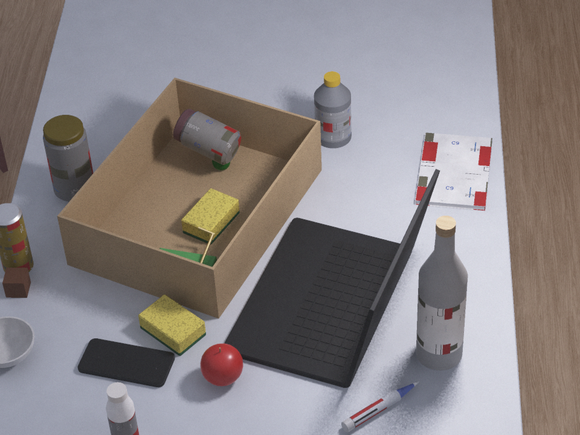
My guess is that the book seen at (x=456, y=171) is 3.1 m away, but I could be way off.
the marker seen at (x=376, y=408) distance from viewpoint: 2.32 m
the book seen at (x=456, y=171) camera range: 2.7 m
